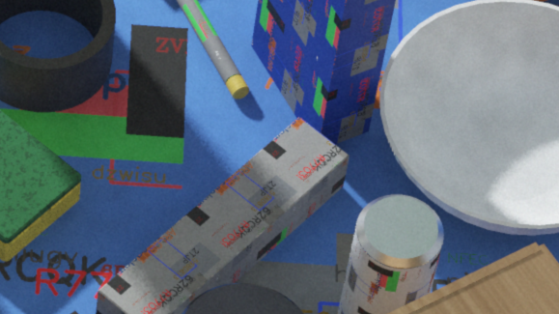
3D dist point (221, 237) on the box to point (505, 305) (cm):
38
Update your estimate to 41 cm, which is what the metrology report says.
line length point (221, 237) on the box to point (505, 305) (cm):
41
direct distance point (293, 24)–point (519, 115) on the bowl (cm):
19
